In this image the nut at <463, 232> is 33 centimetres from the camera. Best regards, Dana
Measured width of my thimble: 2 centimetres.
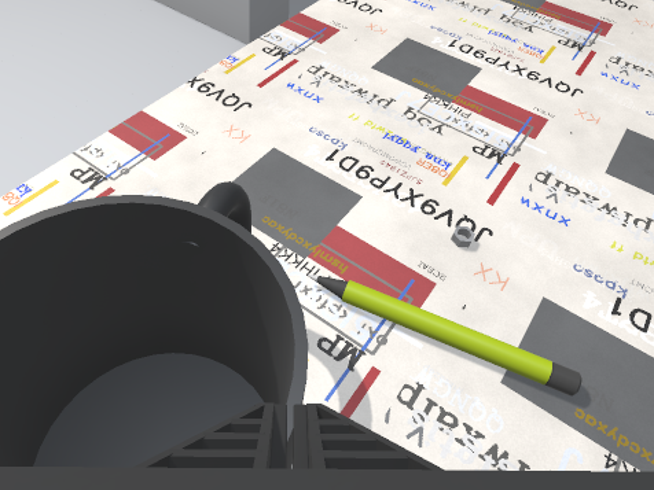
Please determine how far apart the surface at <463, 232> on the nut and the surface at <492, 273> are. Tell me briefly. 3 centimetres
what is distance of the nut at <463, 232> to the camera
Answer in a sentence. That's 33 centimetres.
